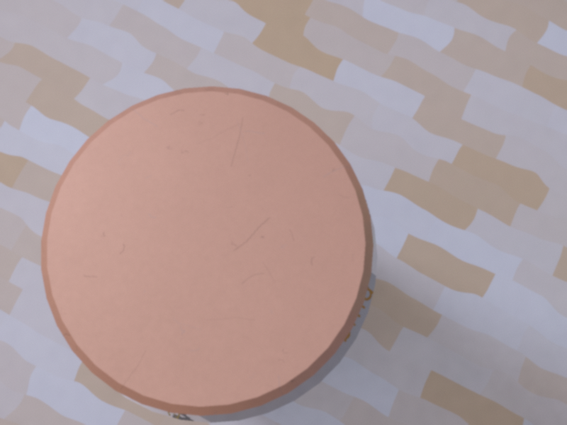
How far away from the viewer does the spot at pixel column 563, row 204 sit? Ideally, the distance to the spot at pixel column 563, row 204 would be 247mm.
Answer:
290mm
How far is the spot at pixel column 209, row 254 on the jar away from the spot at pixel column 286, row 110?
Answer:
37mm
